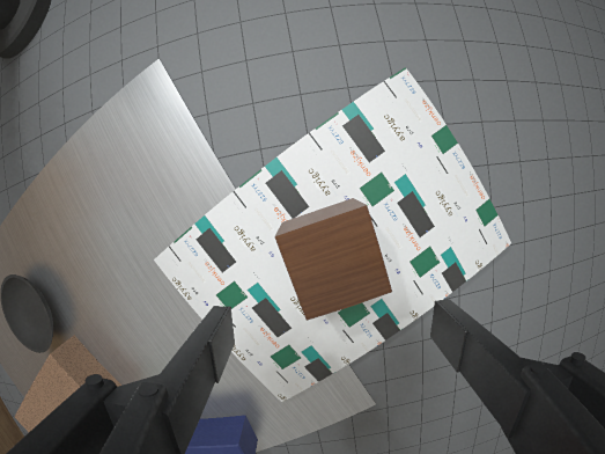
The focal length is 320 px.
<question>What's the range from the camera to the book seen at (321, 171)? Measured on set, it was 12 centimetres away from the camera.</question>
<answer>The stated value is 12 centimetres.</answer>
